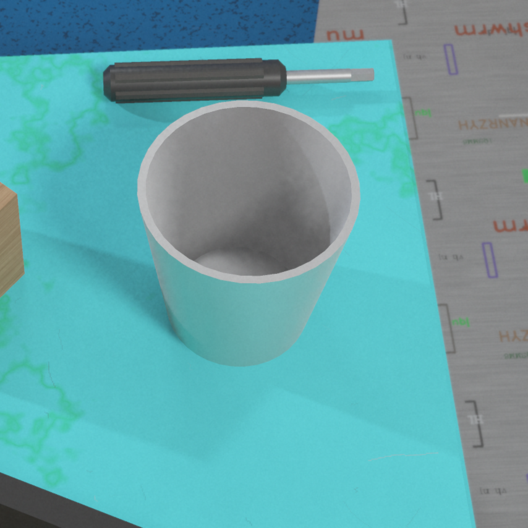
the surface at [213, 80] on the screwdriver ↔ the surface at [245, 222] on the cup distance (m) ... 0.08
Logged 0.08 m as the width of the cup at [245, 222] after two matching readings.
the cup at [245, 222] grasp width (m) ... 0.08
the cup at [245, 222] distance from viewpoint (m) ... 0.74
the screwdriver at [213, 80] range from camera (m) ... 0.78
